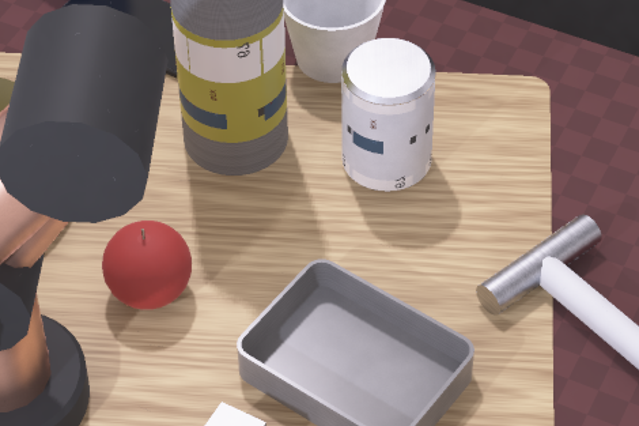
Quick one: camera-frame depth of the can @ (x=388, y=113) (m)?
1.46 metres
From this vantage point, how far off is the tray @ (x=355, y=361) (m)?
1.42 metres
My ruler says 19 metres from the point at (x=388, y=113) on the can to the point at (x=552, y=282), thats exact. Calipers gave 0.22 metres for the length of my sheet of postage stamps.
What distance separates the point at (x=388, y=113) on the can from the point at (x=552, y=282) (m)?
I think there's been a mix-up: it looks like 0.18 metres, not 19 metres.
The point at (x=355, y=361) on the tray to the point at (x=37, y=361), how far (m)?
0.24 metres
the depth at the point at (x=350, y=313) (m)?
1.45 metres
